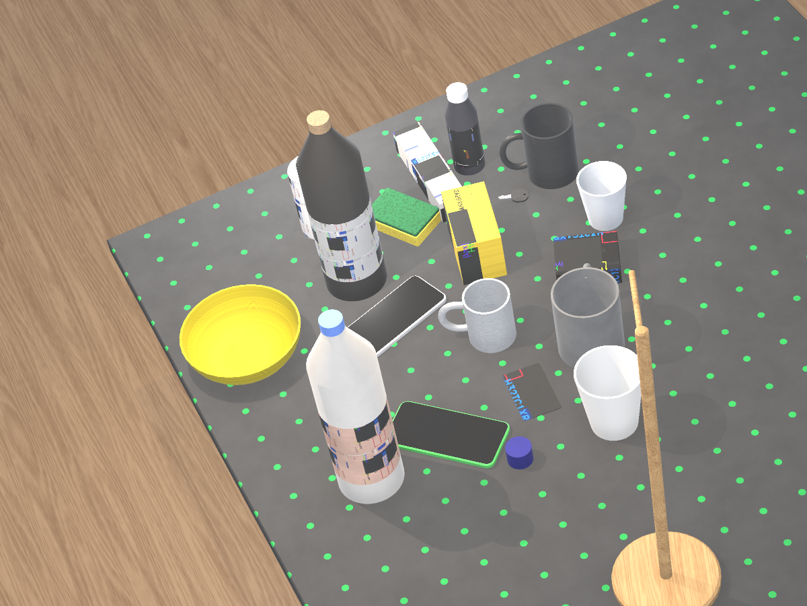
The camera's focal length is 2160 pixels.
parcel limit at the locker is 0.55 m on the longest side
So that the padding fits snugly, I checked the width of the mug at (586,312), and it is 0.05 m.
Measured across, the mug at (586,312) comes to 0.05 m.
